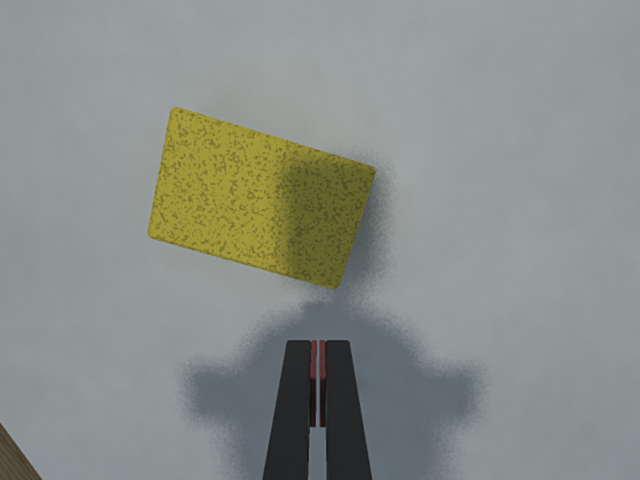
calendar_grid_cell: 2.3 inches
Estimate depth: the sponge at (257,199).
6.1 inches
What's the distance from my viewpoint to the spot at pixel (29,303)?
7.7 inches
